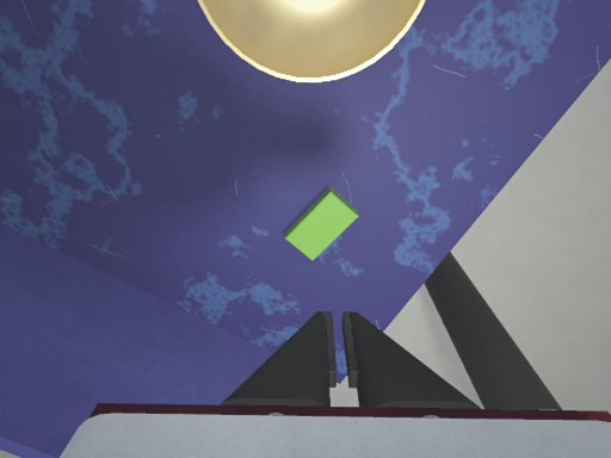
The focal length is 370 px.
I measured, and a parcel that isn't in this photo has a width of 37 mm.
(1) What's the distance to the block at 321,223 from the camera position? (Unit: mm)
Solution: It's about 364 mm away.
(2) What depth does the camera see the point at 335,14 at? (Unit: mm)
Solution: Its depth is about 307 mm.
